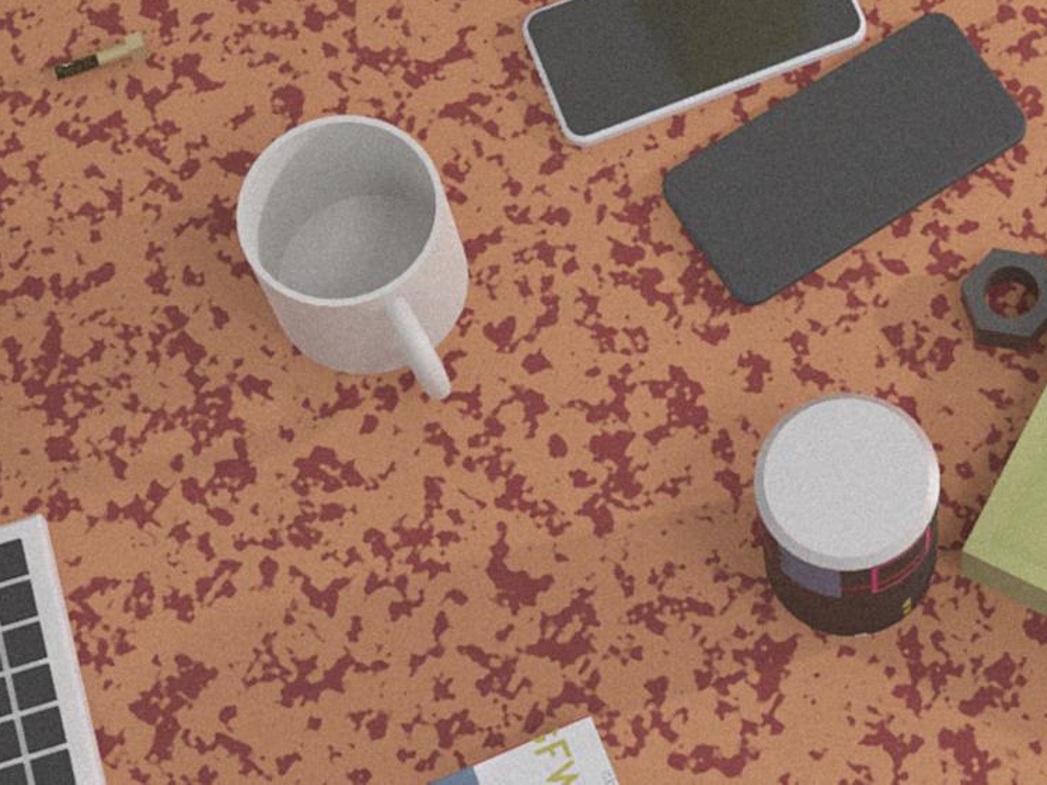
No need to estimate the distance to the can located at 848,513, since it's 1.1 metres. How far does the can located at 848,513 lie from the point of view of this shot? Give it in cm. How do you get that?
Distance ~ 110.0 cm (as stated)
No estimate is needed, so the answer is 110.0 cm.
